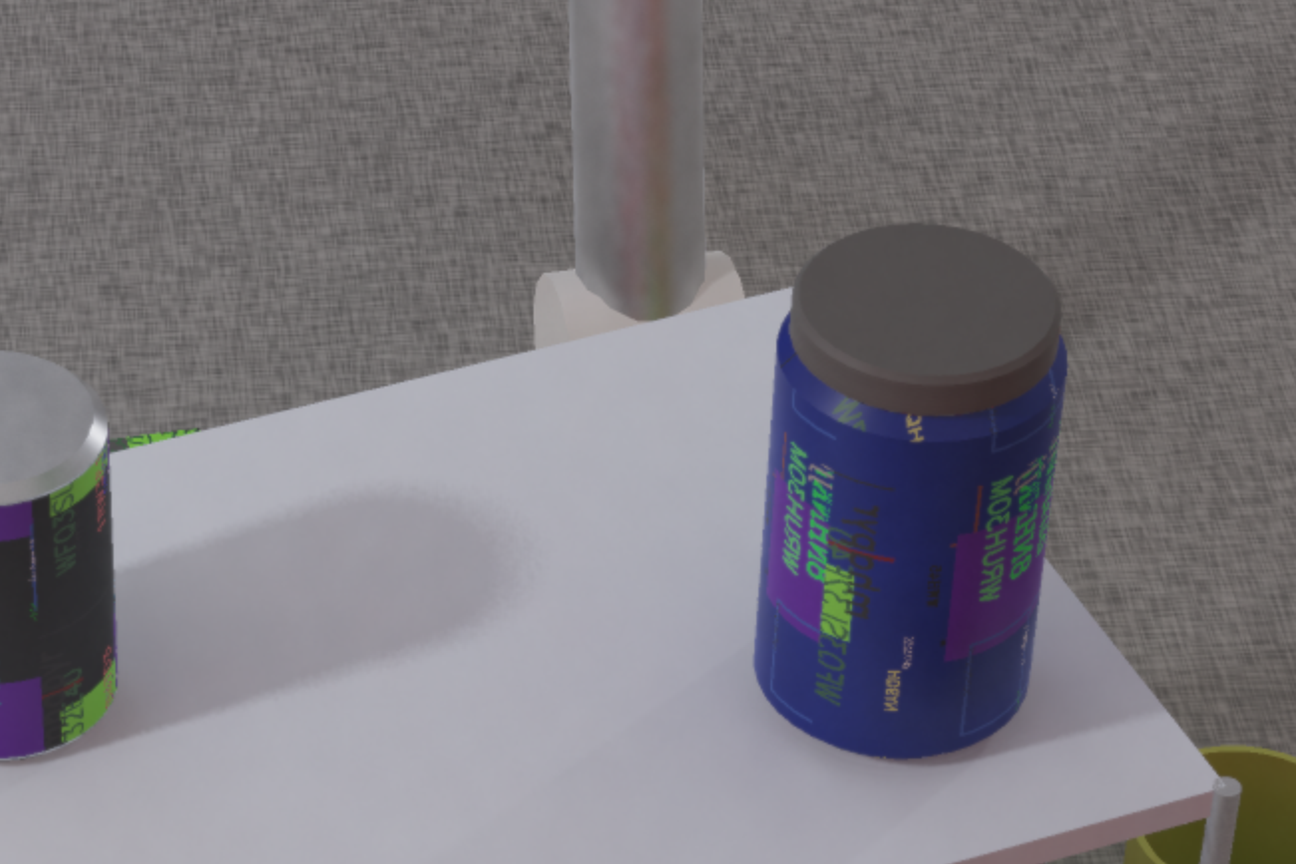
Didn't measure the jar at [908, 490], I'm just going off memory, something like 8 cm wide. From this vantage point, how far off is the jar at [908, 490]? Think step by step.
Actual size ~ 8.4 cm
Edges: (766, 480), (1050, 501)
Size in the image = sqrt((1050 - 766)**2 + (501 - 480)**2) = 285 px
Focal length ~ 4860 px
Distance from the camera = focal length * actual size / size in the image = 4860 * 8.4 / 285 = 143.2 cm
